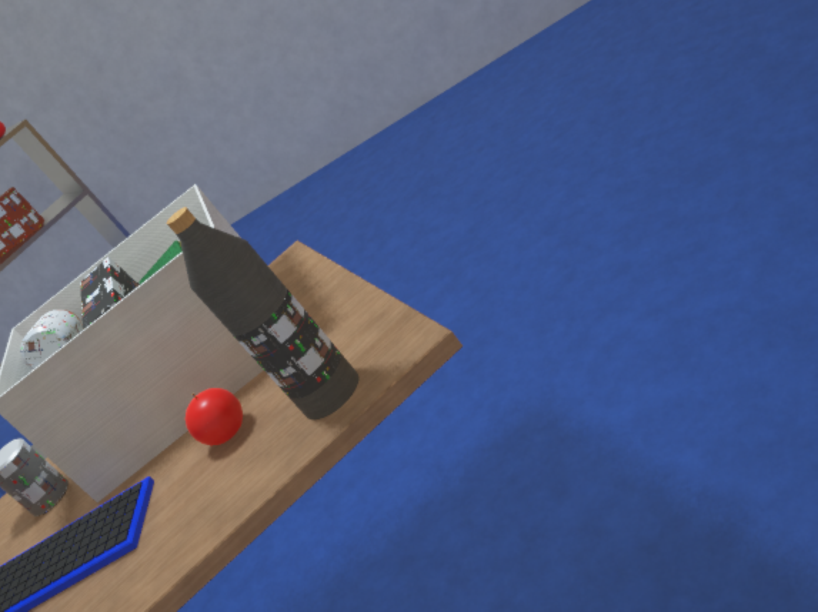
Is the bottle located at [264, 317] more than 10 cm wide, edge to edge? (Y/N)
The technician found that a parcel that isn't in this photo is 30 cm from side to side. N
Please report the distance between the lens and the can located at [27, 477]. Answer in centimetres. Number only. 138.3
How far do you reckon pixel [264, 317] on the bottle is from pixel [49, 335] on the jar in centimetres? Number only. 48.3
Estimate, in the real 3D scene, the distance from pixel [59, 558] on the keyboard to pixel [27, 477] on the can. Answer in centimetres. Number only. 20.1
